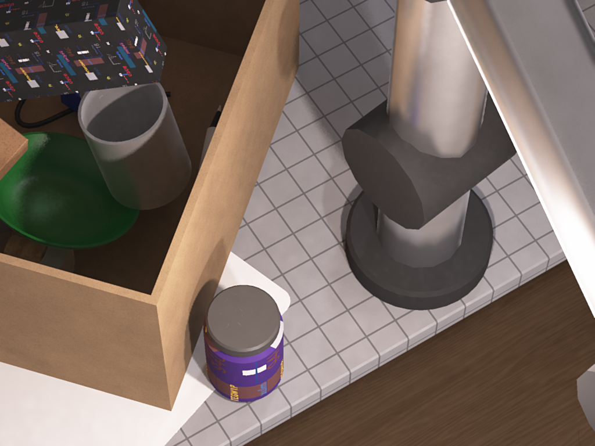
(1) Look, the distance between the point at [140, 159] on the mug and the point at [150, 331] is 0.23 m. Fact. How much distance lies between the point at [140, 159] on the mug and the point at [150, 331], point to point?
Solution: 0.23 m
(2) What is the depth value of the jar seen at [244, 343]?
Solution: 1.99 m
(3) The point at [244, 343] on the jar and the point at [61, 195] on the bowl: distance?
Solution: 0.32 m
